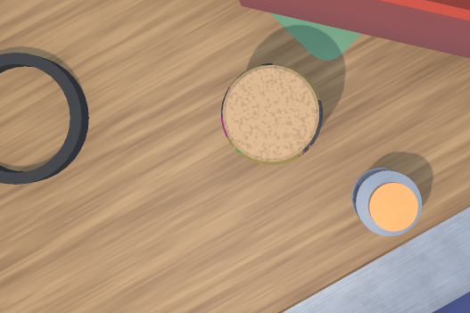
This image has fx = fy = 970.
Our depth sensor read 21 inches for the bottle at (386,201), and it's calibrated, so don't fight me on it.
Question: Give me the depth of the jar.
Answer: 19.6 inches.

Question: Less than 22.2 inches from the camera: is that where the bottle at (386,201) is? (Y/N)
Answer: Y.

